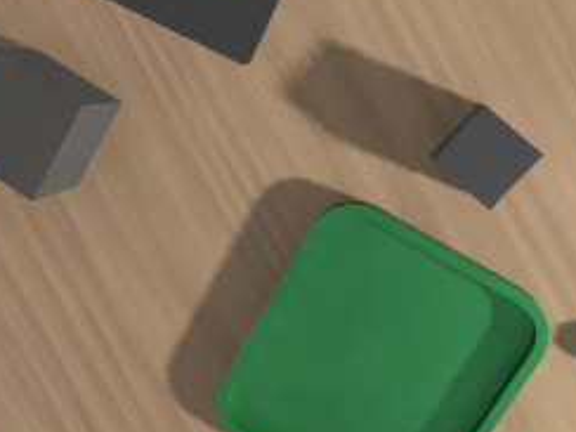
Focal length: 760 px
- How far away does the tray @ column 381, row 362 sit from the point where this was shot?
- 322 mm
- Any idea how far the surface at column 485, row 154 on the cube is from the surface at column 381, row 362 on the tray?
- 99 mm
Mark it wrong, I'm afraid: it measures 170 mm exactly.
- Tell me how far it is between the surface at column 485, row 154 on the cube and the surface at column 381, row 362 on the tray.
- 170 mm
